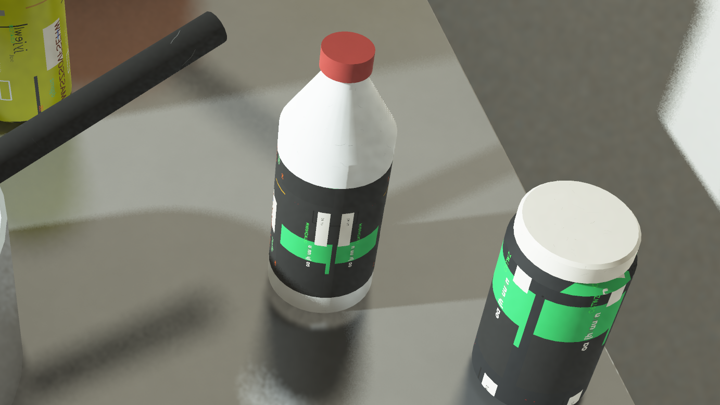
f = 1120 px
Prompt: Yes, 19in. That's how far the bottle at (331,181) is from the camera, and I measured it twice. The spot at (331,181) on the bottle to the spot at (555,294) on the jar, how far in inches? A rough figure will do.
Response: 4in

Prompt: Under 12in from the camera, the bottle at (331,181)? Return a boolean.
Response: false

